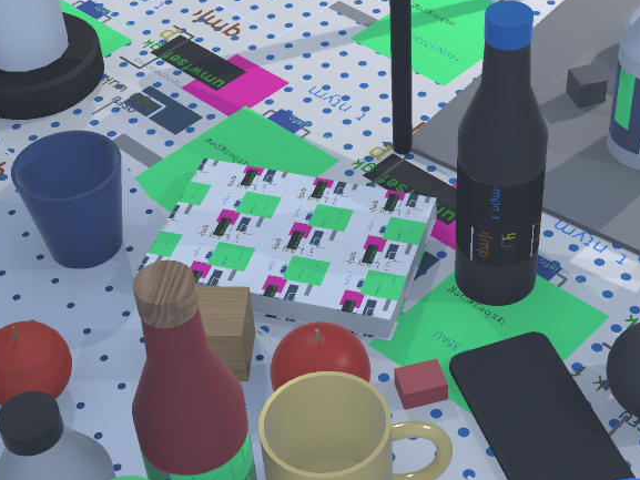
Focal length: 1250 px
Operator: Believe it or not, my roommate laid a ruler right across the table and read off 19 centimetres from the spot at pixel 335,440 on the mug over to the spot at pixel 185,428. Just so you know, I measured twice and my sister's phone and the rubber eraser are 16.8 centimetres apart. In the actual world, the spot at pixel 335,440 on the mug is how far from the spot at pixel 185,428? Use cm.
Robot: 19 centimetres
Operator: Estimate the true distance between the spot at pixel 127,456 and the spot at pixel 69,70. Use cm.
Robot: about 44.6 centimetres
